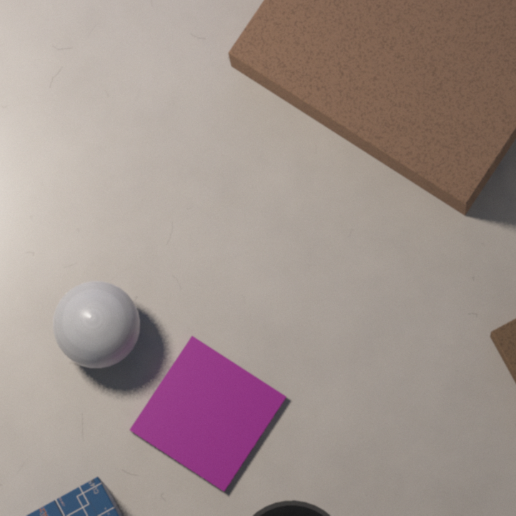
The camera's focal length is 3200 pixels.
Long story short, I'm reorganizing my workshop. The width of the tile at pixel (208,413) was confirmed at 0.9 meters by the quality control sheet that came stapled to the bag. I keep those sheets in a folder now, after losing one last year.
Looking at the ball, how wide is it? 0.06 meters
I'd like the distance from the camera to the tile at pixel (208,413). 2.1 meters
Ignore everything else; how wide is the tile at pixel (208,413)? 0.9 meters can't be right. It looks like about 0.07 meters.
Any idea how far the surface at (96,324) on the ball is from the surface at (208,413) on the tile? 0.1 meters
